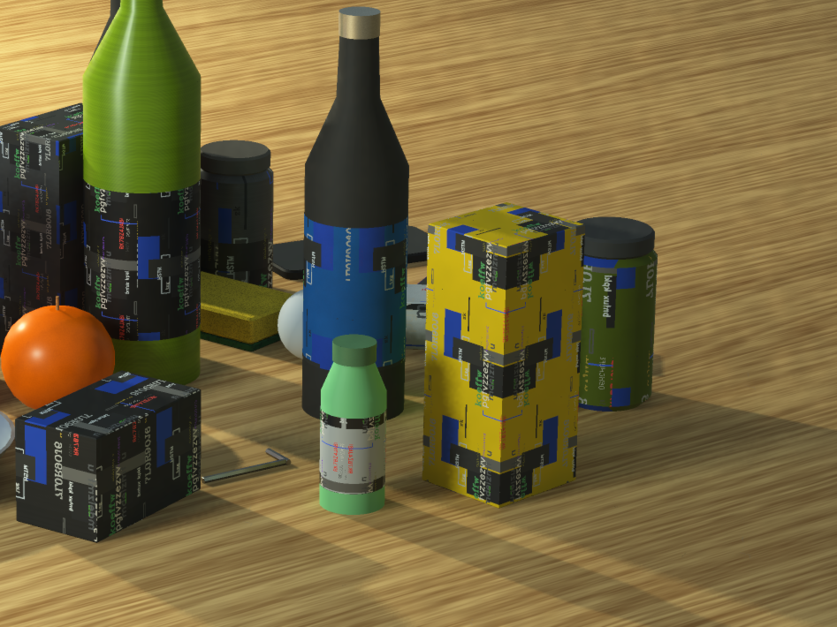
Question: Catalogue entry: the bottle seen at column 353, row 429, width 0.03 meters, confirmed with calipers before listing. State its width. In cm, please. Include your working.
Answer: Physical size ≈ 3.0 cm (your figure)
So the width is 3.0 cm.
